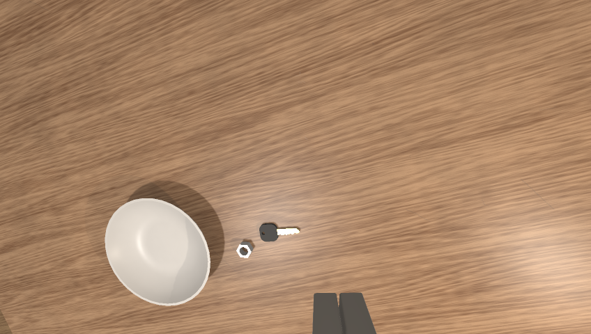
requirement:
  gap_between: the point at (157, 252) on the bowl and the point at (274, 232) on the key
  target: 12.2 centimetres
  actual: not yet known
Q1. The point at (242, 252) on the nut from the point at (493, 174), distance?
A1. 28 centimetres.

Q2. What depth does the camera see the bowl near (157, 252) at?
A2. 40 centimetres.

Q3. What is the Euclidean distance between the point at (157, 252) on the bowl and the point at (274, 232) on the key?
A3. 15.8 centimetres.

